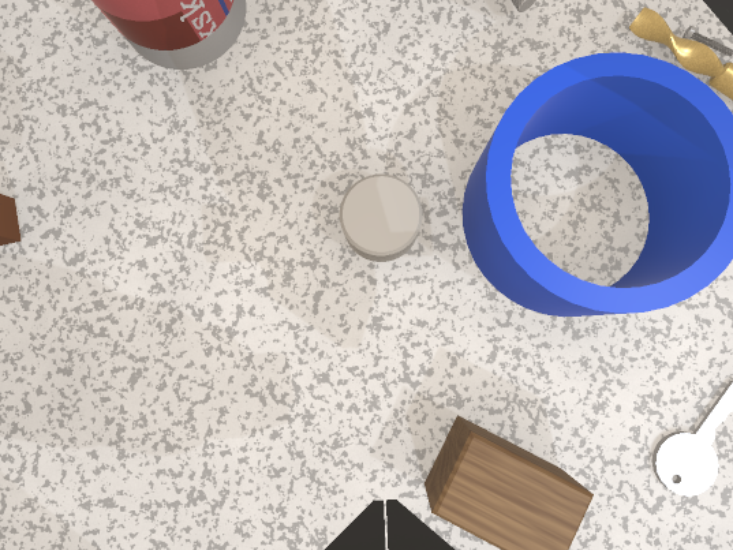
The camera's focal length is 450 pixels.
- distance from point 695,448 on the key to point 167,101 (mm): 284
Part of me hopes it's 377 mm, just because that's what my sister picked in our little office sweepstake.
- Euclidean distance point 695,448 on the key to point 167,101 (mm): 284
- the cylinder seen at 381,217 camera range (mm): 186
